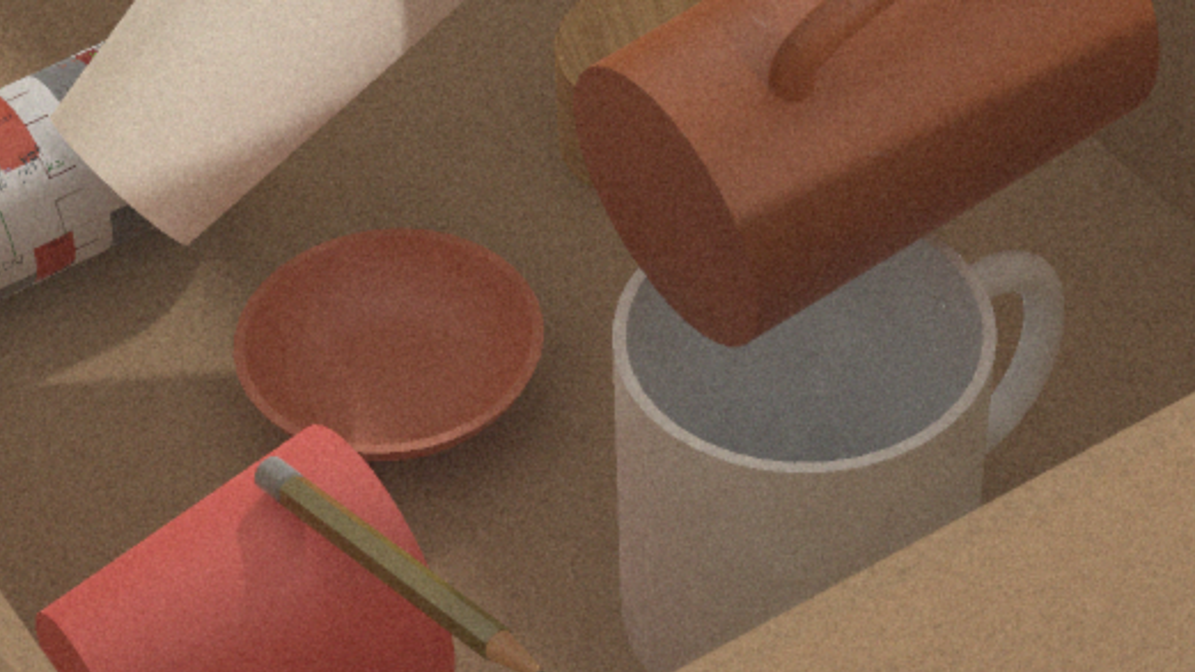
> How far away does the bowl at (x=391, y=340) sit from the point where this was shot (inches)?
The z-distance from the camera to the bowl at (x=391, y=340) is 35.1in.
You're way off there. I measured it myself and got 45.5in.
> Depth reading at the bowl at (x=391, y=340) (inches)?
In camera coordinates, the bowl at (x=391, y=340) has a depth of 45.5in.
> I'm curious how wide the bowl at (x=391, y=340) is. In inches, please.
The true width of the bowl at (x=391, y=340) is 4.2in.
